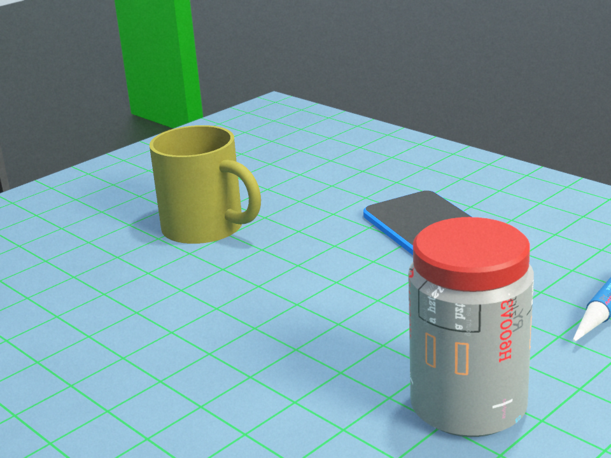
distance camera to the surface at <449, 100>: 147.5 inches
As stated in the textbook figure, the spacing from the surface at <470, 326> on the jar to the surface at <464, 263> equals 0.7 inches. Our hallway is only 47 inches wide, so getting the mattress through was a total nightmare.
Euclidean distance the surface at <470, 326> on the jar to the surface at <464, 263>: 0.7 inches
